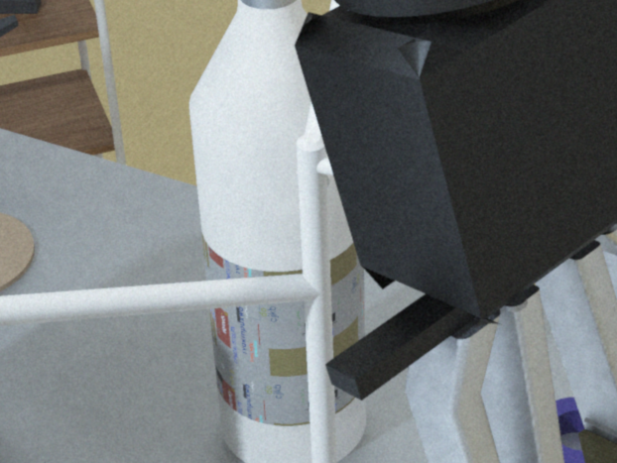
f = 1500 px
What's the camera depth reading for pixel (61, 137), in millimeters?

2134 mm.

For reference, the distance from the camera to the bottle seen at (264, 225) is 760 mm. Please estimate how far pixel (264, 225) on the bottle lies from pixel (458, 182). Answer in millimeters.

491 mm.

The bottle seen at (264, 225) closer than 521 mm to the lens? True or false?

False.

